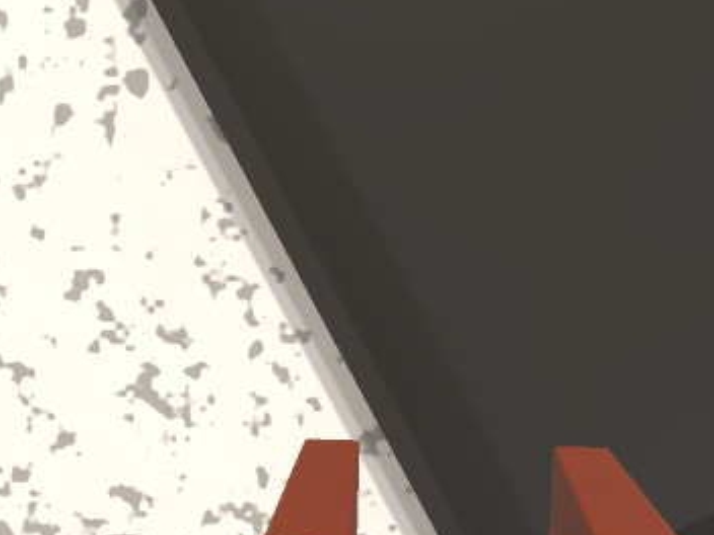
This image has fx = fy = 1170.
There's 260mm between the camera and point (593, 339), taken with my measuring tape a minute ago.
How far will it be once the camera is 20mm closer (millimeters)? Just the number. 240
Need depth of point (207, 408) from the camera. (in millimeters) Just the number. 270
